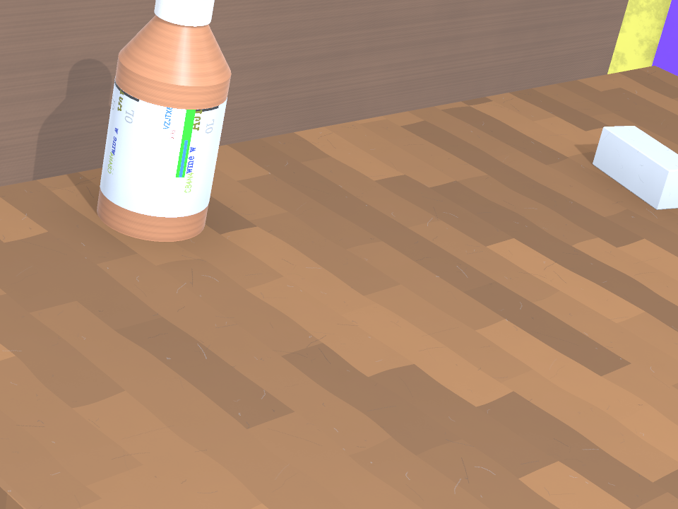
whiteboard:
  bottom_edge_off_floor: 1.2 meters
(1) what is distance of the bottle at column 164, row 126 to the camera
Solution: 0.801 meters
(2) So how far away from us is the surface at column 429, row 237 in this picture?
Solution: 0.905 meters
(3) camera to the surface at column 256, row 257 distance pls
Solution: 0.838 meters
